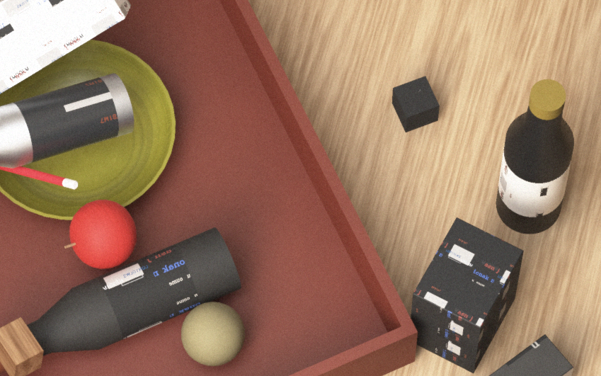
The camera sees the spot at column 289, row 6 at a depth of 2.58 meters.
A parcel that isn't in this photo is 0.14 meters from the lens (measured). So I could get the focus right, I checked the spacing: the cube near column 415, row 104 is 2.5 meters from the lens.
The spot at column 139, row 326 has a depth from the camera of 2.41 meters.
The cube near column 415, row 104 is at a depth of 2.5 meters.
